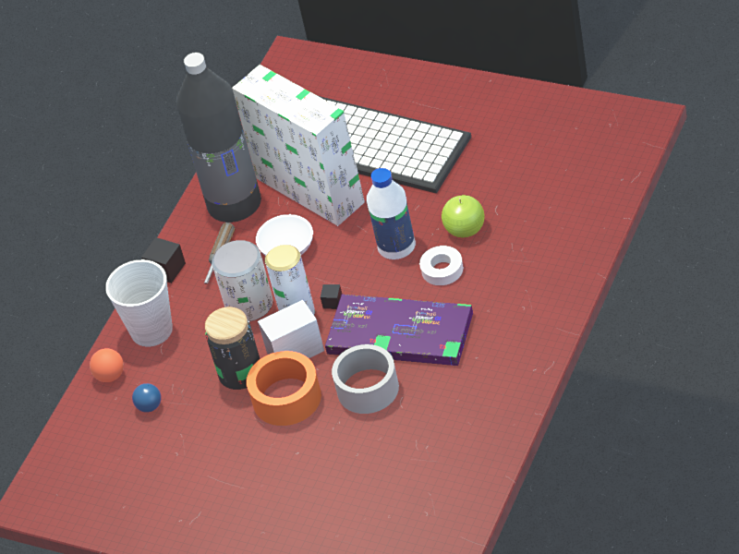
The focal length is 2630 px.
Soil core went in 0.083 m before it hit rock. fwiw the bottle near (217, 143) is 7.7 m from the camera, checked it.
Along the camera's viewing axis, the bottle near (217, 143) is 7.7 m out.
